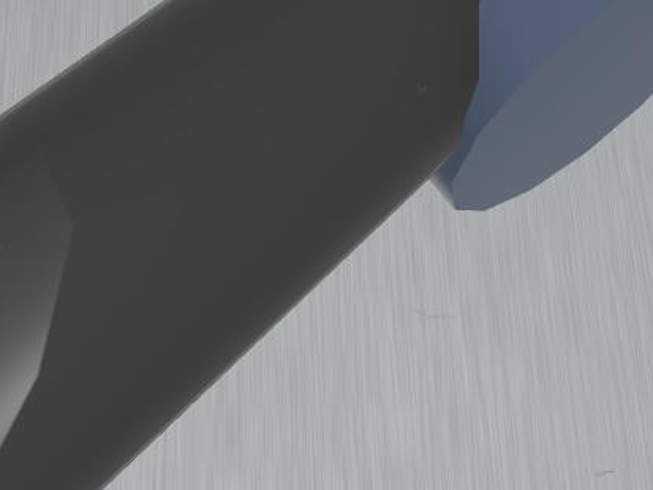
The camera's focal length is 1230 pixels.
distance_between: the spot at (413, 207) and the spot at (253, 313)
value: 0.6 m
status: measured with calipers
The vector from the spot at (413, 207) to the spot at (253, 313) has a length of 0.6 m.
